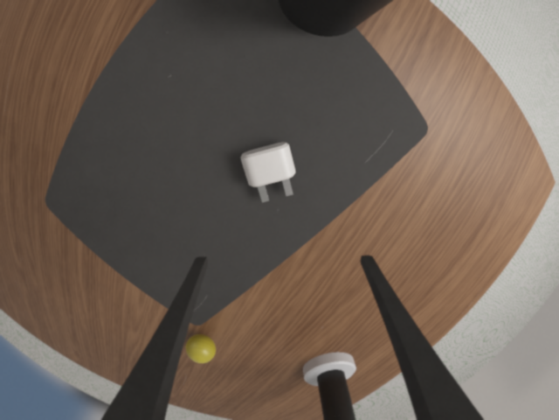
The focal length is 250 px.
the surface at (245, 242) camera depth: 25.2 centimetres
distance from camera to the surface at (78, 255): 25.3 centimetres
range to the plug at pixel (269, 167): 19.8 centimetres
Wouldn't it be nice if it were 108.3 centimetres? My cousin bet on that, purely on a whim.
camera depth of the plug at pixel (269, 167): 19.8 centimetres
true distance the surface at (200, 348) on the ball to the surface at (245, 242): 16.8 centimetres
